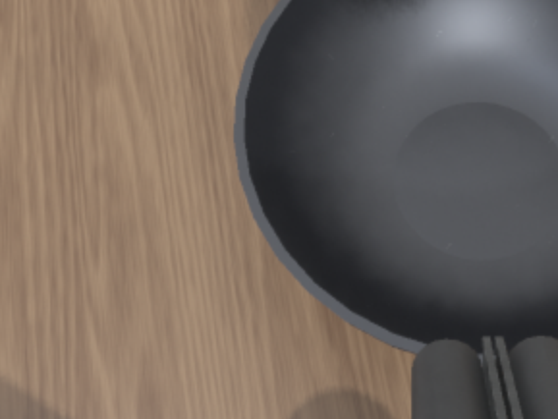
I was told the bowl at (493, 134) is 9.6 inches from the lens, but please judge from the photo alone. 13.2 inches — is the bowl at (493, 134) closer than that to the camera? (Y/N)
Y
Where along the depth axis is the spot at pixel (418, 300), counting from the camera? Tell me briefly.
Depth: 10.4 inches.
